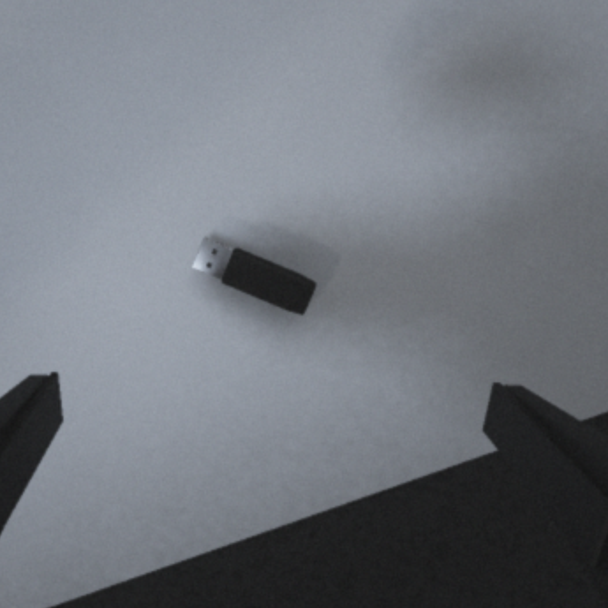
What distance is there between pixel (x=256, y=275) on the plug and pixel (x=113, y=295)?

5.7 cm.

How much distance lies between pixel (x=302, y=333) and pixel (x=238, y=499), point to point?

6.9 cm.

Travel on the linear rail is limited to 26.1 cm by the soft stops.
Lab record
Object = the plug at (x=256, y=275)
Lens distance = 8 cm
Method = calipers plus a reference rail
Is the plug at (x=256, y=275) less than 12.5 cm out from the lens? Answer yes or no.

Yes.

